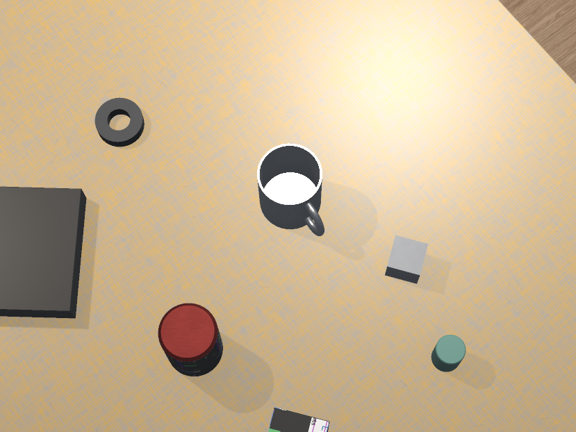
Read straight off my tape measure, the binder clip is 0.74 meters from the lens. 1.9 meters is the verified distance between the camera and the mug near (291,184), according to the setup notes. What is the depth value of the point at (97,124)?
~1.92 meters.
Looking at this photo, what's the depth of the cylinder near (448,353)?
~1.75 meters.
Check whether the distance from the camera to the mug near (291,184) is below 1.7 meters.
No.
